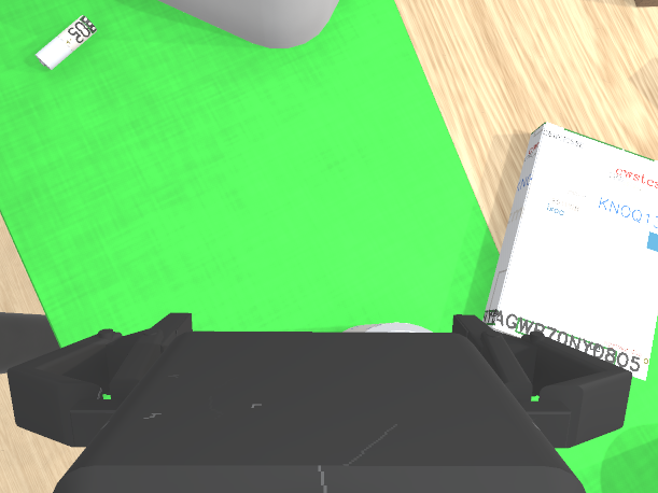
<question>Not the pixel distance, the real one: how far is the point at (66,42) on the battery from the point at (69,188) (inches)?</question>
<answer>I get 4.7 inches.</answer>
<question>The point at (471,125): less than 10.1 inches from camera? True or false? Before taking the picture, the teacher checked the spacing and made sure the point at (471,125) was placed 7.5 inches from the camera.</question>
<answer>true</answer>
